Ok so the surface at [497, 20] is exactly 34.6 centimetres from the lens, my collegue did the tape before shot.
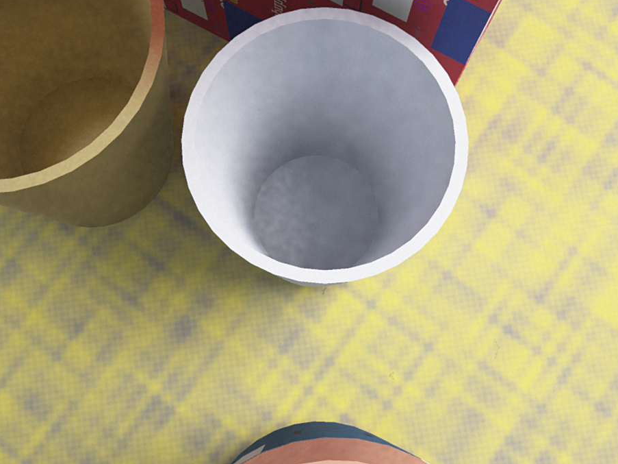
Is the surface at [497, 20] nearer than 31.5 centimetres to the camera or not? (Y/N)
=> N
